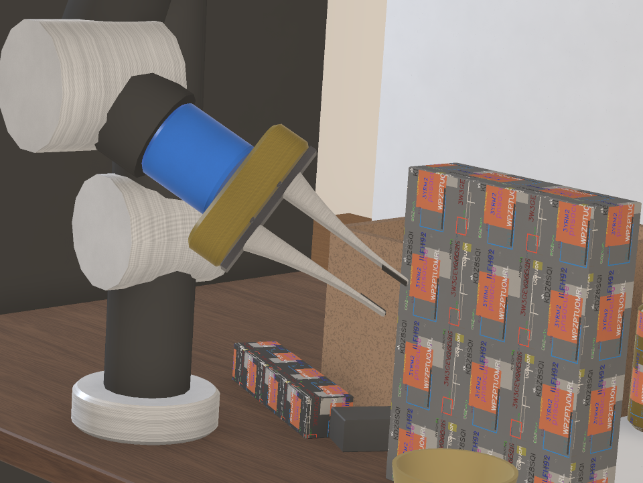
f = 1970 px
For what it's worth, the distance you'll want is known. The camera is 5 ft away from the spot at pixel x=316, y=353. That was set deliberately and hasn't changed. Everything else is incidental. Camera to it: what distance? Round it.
5 ft
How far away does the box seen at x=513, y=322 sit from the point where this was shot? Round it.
around 4 ft
